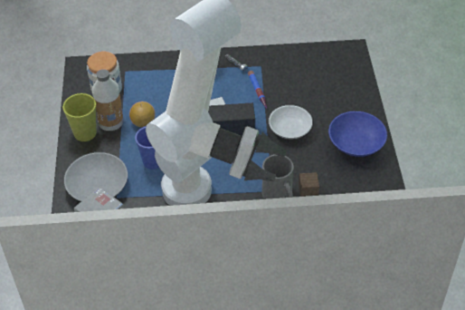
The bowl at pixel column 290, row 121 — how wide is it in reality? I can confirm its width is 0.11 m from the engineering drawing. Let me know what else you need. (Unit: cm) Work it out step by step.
Real span = 11.0 cm (as stated)
No estimate is needed, so the answer is 11.0 cm.
